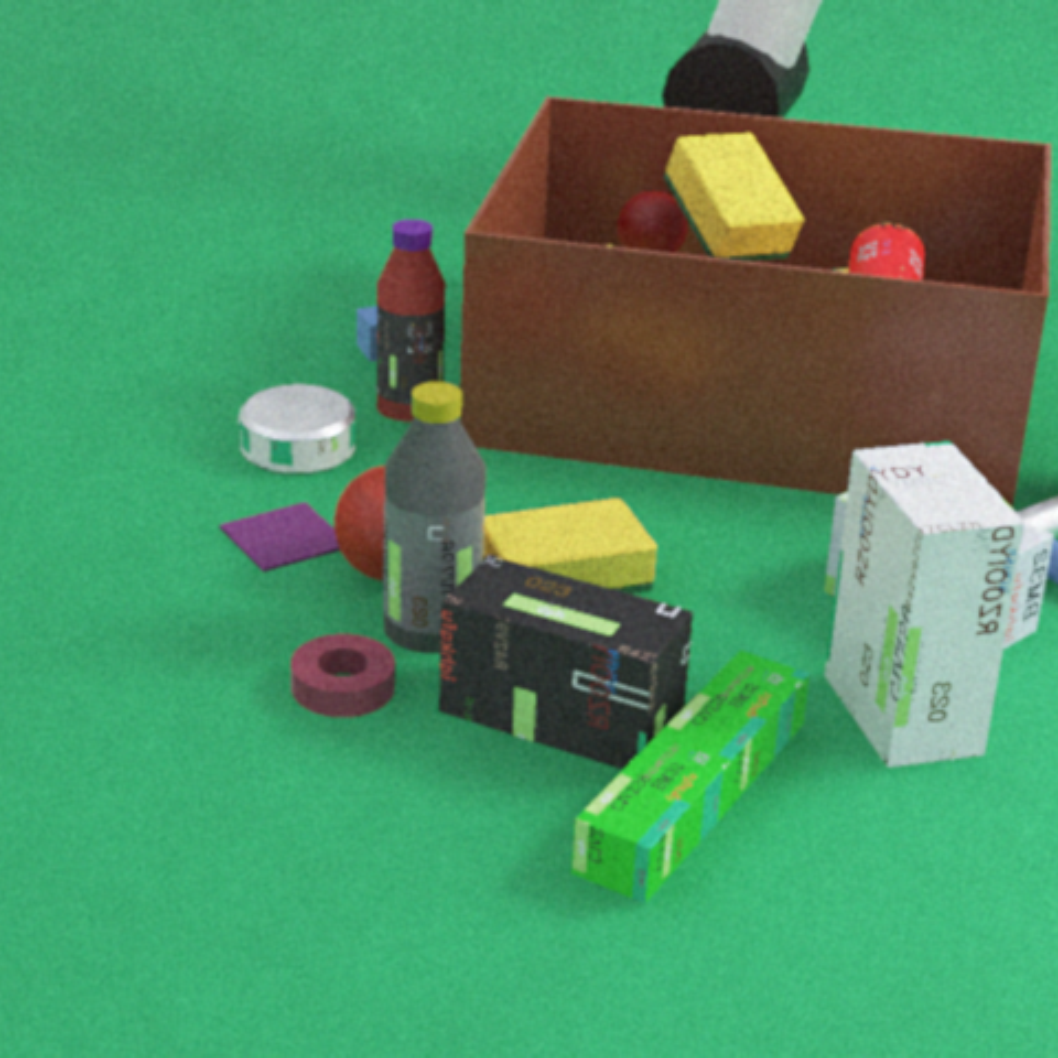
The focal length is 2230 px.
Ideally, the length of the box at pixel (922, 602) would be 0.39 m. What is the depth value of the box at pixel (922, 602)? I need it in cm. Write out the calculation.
True size ≈ 19.0 cm
Edge pixels: (903, 763), (944, 444)
Size in pixels = √((944 - 903)² + (763 - 444)²) = 322 px
Distance = focal length · true size / size in pixels = 2230 · 19.0 / 322 = 131.6 cm
